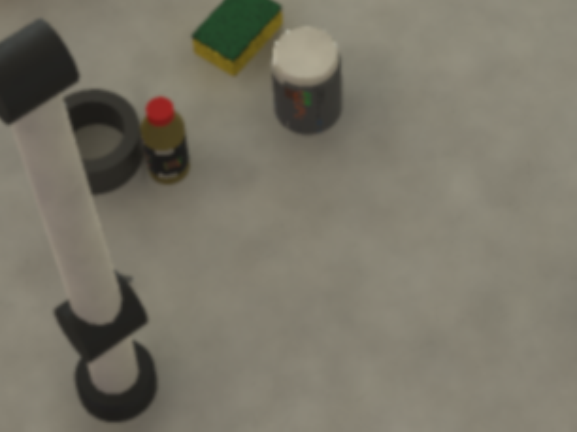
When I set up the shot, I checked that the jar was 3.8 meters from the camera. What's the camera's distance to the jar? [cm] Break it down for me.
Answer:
Depth ≈ 380.0 cm (your figure)
There's nothing to calculate: the depth is 380.0 cm.
